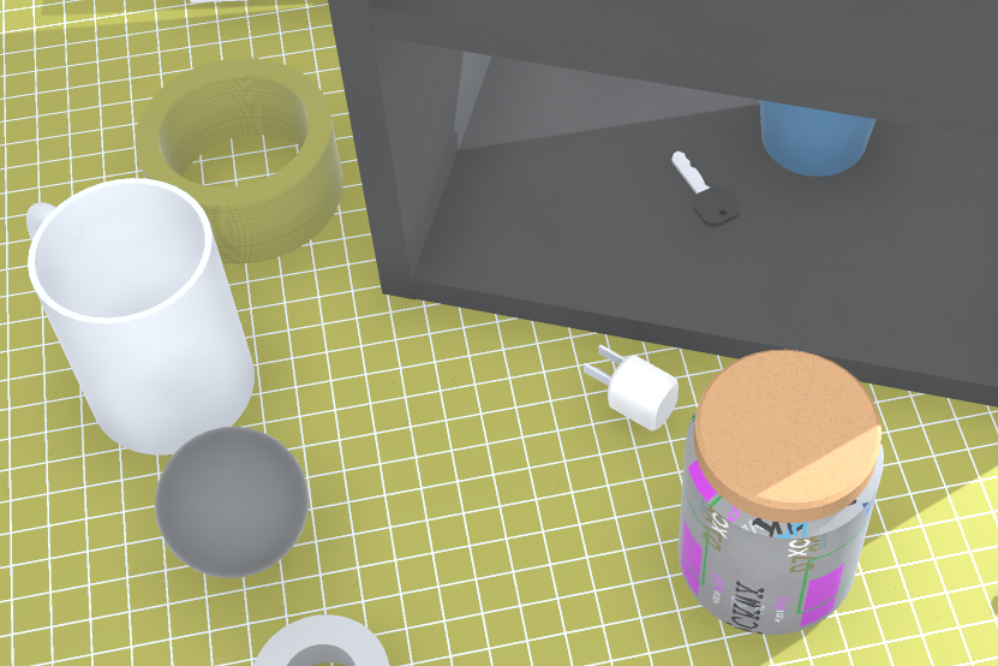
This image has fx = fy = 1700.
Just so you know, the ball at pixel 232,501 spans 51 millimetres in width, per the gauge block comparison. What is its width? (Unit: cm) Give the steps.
Real size = 5.1 cm (your figure)
Answer: 5.1 cm
